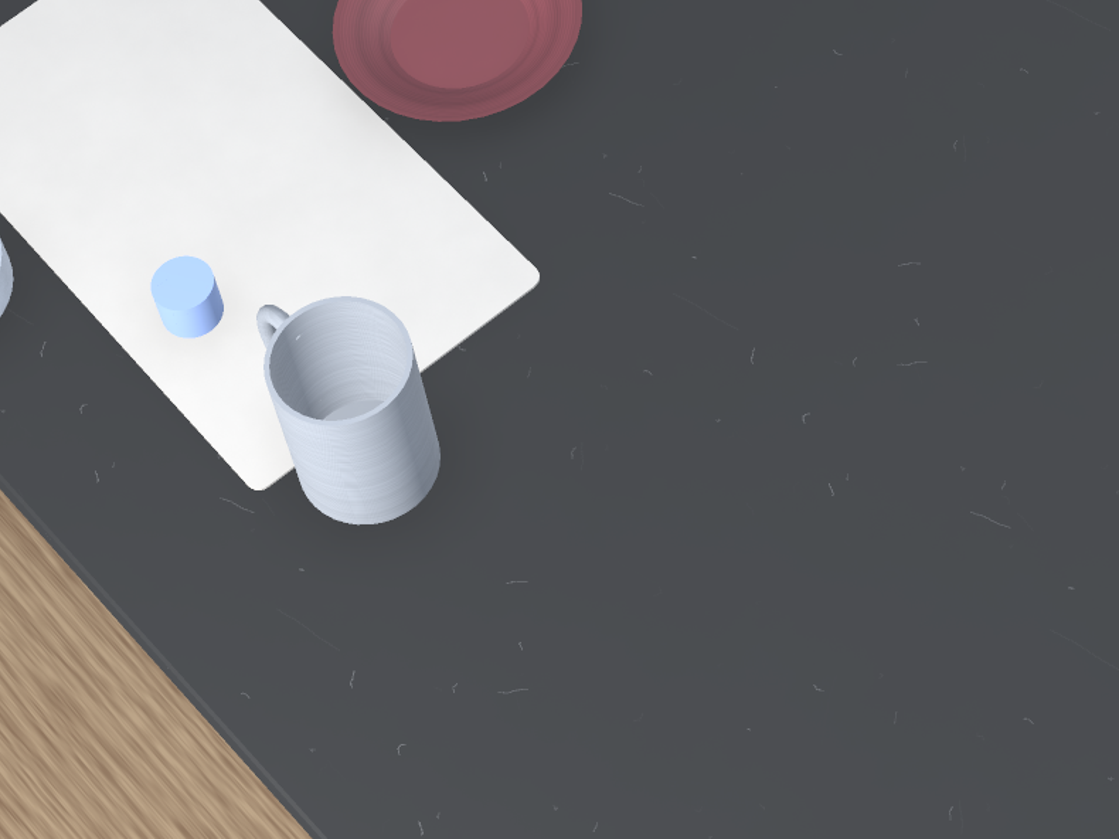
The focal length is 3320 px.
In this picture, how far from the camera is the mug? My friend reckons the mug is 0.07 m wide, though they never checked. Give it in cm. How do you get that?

Real span ~ 7.6 cm
Edge pixels: (280, 425), (422, 387)
Span in the image = sqrt((422 - 280)**2 + (425 - 387)**2) = 147 px
Depth = focal length * real span / span in the image = 3320 * 7.6 / 147 = 171.6 cm
